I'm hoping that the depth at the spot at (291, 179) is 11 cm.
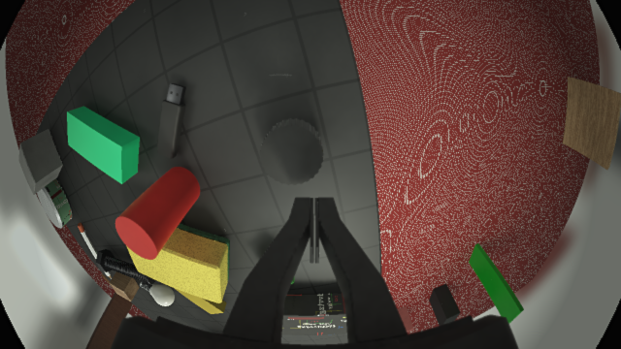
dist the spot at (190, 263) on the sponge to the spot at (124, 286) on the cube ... 22.7 cm
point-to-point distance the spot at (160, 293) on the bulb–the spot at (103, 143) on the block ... 20.8 cm
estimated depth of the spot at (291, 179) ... 12.4 cm
